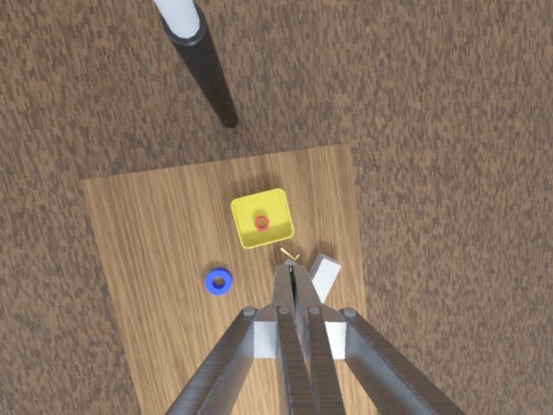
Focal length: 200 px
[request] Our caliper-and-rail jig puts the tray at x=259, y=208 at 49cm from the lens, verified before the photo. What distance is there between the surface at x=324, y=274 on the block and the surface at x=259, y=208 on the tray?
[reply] ~22.1cm
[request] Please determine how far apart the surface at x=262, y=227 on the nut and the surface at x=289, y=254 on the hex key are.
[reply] ~10cm
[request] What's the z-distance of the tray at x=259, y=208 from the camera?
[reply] 49cm
